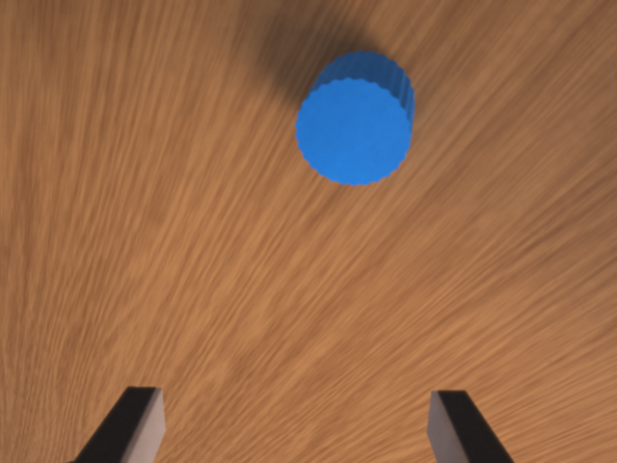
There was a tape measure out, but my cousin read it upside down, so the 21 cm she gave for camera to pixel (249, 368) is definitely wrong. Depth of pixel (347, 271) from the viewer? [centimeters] 21 cm
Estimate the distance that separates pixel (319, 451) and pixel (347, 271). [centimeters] 17 cm
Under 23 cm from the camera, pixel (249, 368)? No
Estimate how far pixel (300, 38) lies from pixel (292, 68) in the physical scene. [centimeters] 1 cm
